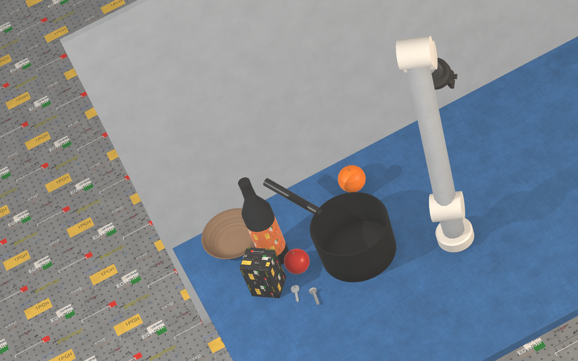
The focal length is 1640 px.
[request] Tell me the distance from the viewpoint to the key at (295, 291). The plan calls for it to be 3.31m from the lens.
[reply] about 4.1m
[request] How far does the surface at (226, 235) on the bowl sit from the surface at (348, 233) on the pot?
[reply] about 0.33m
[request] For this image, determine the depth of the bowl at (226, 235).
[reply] about 4.28m
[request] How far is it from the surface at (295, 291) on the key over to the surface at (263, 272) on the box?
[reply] about 0.12m
